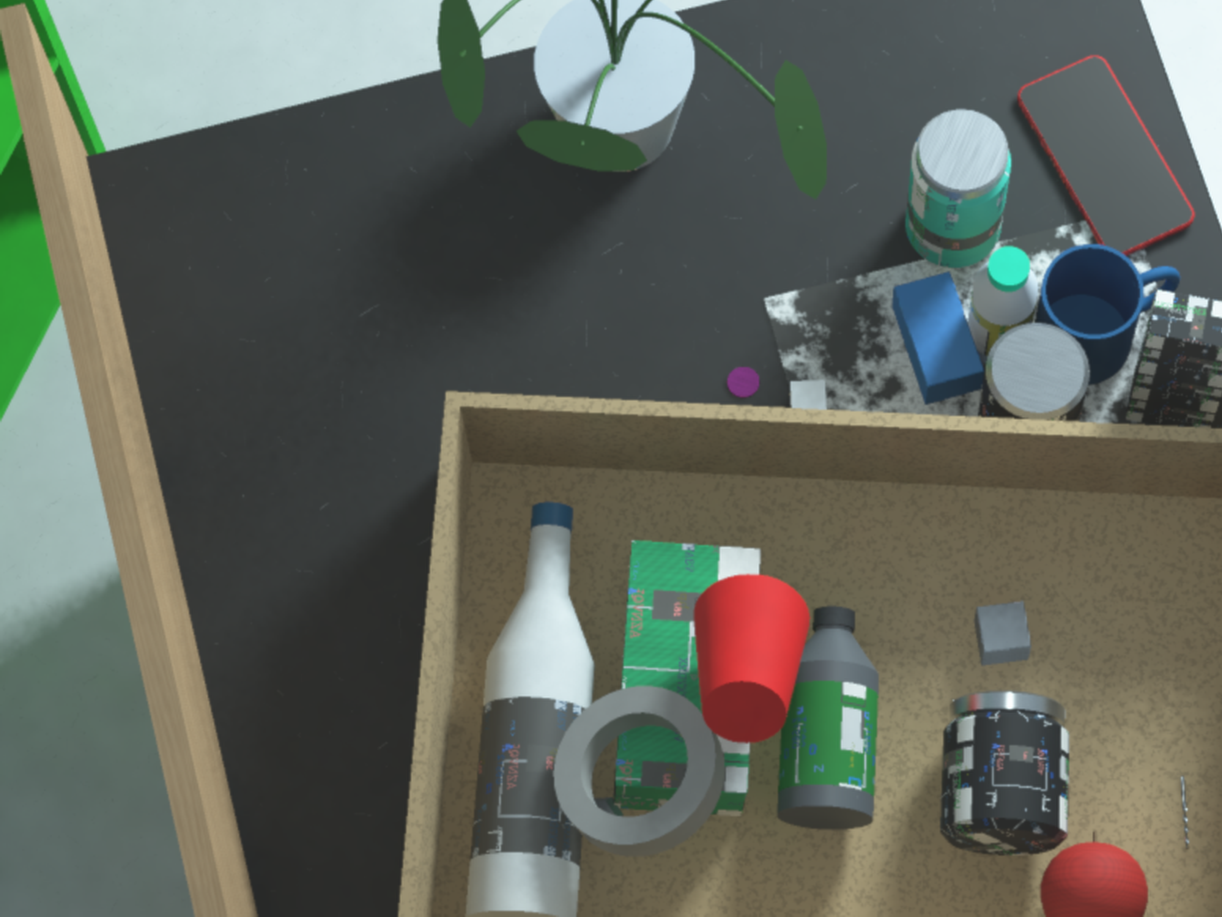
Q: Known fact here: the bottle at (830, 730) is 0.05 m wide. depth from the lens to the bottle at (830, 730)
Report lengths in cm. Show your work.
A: Physical size: about 5.0 cm (as stated)
Opposite edges: (786, 716), (876, 720)
Apparent size = sqrt((876 - 786)^2 + (720 - 716)^2) = 90 px
Focal length: about 3560 px
Distance from the camera = focal length * physical size / apparent size = 3560 * 5.0 / 90 = 197.8 cm
